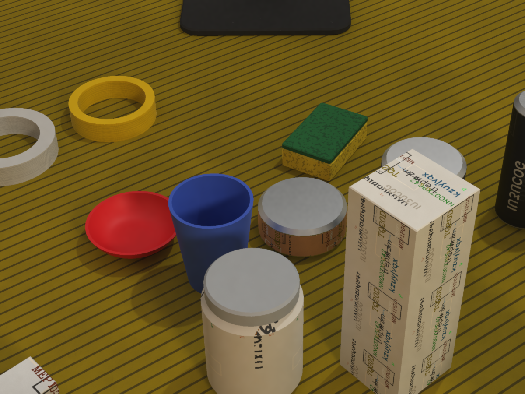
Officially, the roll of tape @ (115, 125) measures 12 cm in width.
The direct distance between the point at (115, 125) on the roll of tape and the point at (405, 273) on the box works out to 59 cm.
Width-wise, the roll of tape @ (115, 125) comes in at 12 cm.
